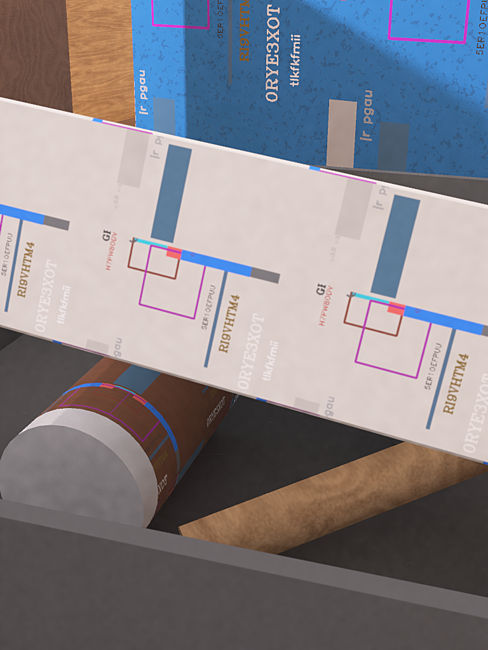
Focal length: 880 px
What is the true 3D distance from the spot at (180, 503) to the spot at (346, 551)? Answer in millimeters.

83

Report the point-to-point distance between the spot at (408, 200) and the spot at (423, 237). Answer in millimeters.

9

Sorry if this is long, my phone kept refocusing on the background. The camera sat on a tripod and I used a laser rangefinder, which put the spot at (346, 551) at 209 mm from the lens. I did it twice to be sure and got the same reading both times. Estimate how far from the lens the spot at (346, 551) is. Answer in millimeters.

209

